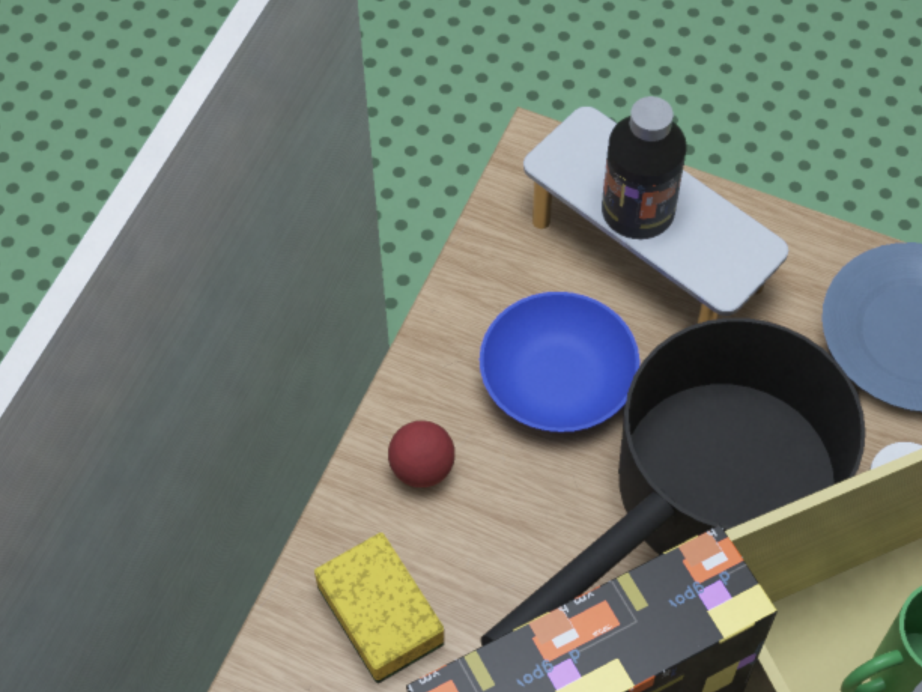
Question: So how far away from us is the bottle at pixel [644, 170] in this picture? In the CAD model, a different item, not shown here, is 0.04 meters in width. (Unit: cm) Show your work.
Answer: True size ≈ 5.5 cm
Opposite edges: (607, 162), (681, 173)
Size in pixels = sqrt((681 - 607)^2 + (173 - 162)^2) = 75 px
Focal length ≈ 1710 px
Depth = focal length * true size / size in pixels = 1710 * 5.5 / 75 = 125.4 cm
